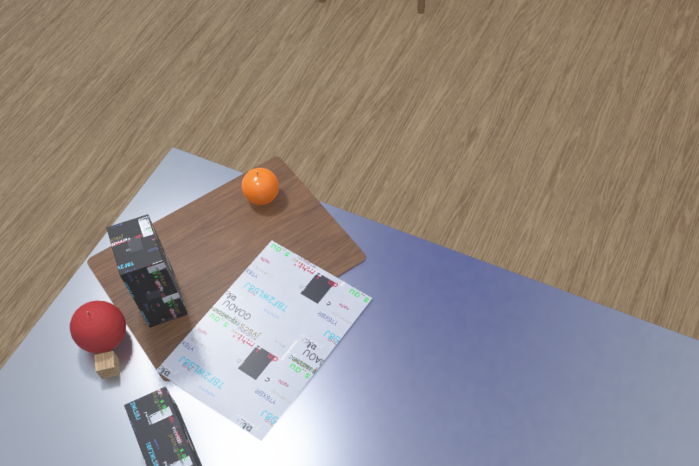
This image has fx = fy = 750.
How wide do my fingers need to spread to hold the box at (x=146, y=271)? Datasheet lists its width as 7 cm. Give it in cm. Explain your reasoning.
True size = 7.0 cm, as given
Answer: 7.0 cm
